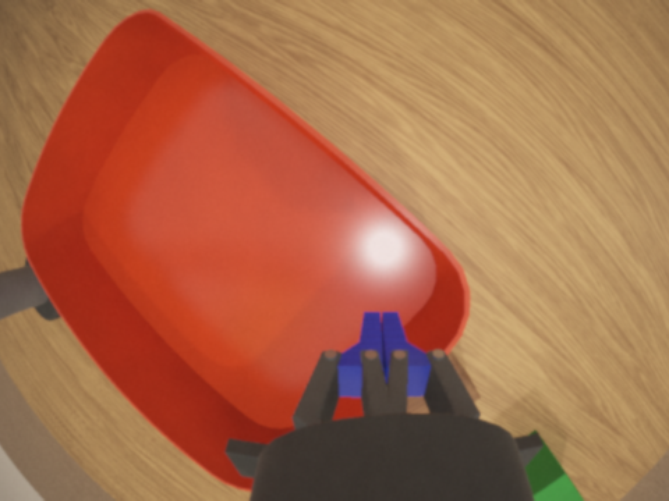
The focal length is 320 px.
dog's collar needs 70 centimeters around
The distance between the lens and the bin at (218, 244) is 23 centimeters.
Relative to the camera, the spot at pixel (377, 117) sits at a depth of 20.7 centimeters.
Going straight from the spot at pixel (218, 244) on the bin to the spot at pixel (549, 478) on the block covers 32.3 centimeters.
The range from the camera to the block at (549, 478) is 16.1 centimeters.
